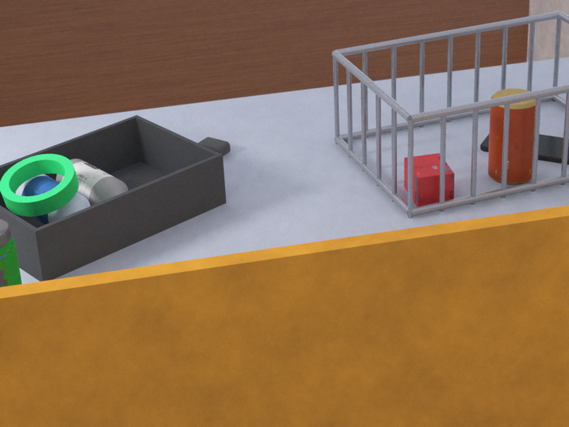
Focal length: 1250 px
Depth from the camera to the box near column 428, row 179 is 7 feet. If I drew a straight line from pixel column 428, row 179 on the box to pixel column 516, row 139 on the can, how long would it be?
~0.6 feet
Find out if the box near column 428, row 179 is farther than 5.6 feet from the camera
Yep
